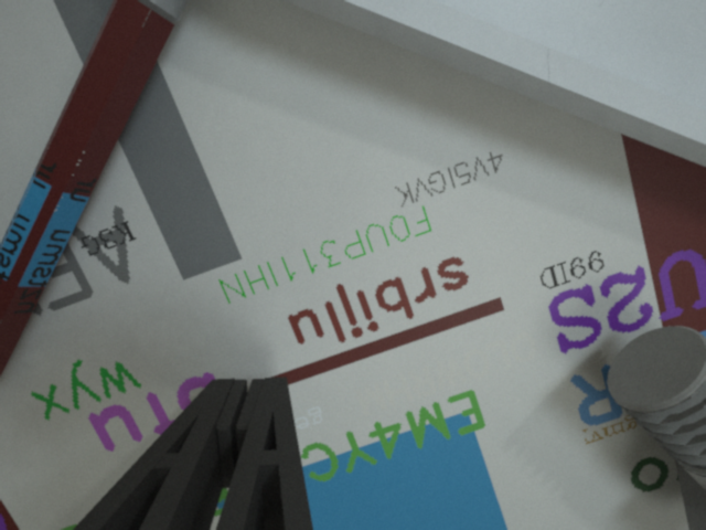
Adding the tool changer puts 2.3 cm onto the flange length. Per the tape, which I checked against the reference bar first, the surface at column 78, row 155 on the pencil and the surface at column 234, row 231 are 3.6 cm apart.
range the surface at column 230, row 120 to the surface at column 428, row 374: 8 cm.
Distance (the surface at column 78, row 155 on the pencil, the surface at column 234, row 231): 3.6 cm.
